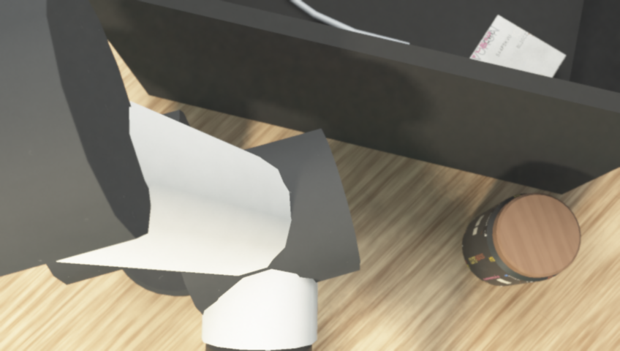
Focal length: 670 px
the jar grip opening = 2.7 inches
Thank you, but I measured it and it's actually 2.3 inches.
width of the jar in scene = 2.3 inches
